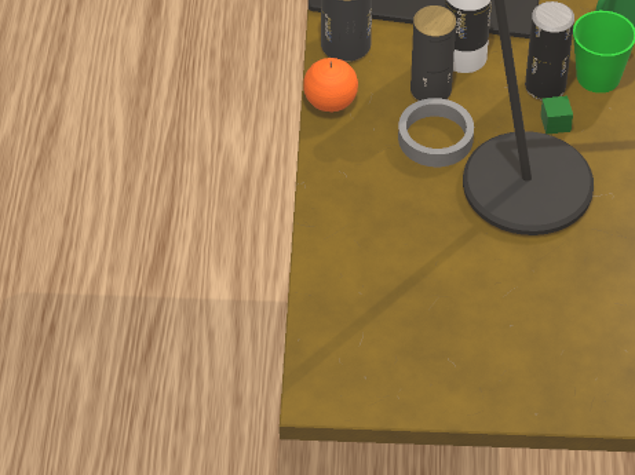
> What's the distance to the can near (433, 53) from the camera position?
Roughly 267cm
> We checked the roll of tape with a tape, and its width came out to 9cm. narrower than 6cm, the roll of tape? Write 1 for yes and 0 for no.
0
